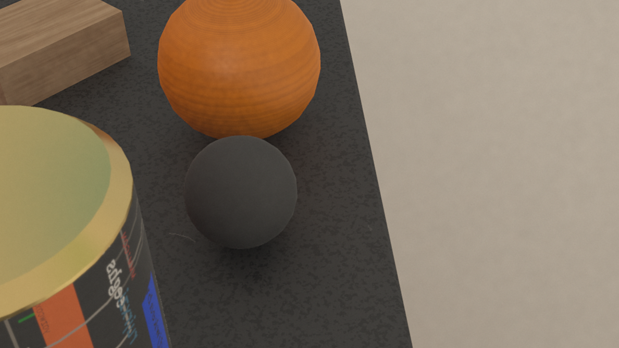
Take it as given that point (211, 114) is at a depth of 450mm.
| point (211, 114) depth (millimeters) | 450 |
